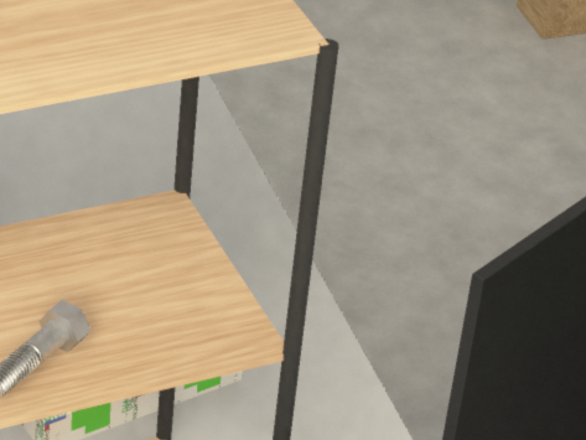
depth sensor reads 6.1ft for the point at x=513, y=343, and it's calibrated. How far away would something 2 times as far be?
That would be 12.2ft.

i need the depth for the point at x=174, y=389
It's 5.3ft away.

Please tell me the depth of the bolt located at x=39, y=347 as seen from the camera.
It's 4.4ft away.

